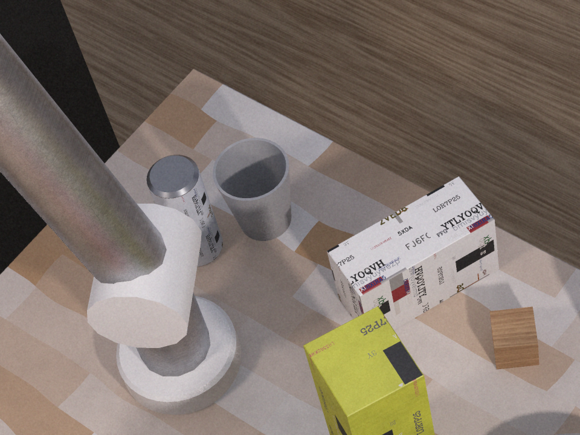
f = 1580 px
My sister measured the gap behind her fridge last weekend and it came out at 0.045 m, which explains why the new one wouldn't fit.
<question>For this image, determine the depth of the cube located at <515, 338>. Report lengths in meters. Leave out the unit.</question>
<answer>1.5</answer>
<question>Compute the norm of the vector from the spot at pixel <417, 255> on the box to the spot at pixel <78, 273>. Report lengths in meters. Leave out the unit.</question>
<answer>0.38</answer>
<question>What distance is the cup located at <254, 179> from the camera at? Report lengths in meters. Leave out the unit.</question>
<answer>1.67</answer>
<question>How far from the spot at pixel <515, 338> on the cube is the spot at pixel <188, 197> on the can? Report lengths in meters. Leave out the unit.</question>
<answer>0.35</answer>
